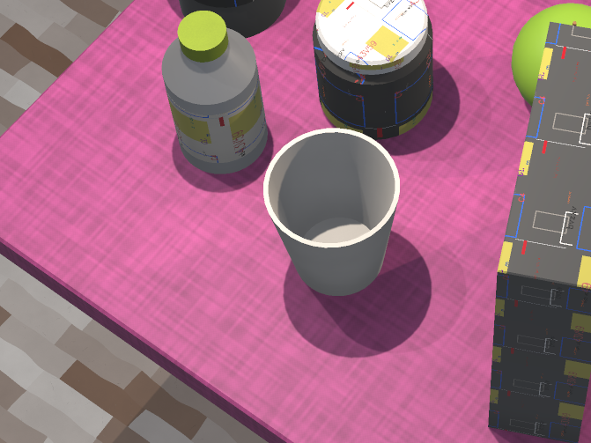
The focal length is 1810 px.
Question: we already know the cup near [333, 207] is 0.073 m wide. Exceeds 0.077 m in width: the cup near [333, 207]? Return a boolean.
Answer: False

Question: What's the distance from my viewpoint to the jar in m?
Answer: 1.037 m.

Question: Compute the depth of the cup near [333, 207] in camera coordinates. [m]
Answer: 1.069 m.

